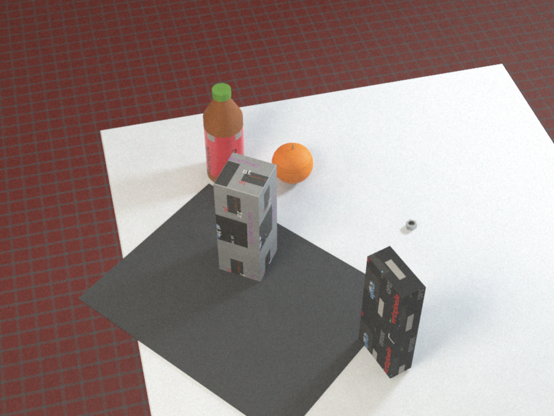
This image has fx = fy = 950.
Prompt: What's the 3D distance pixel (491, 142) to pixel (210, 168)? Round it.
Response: 0.5 m.

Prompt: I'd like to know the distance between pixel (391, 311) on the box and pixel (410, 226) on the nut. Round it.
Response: 0.3 m.

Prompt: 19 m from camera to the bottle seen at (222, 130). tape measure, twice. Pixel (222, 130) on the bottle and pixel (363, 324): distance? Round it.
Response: 0.4 m.

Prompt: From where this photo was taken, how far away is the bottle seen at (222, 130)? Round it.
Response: That 19 m doesn't fit this picture. I'd estimate 1.5 m.

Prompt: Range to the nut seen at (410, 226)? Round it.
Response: 1.5 m.

